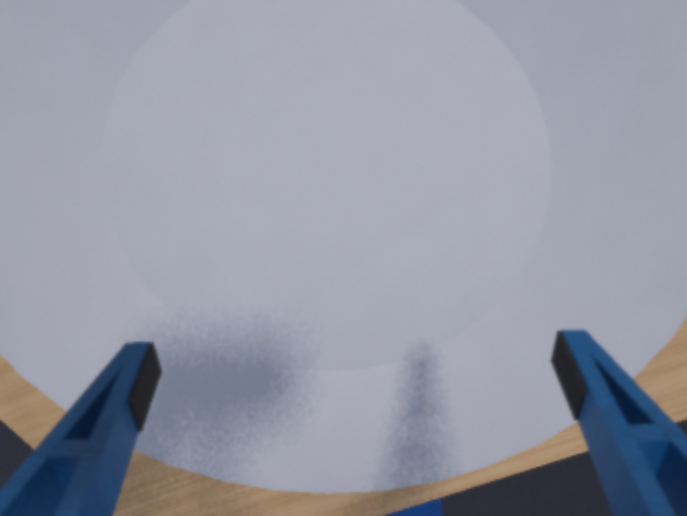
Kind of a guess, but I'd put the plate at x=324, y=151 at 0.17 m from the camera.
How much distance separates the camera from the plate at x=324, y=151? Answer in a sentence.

I'd estimate 0.19 m.

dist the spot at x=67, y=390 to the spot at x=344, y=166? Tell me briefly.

0.14 m

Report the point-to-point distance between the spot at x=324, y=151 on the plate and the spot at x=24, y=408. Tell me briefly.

Looks like 0.18 m.

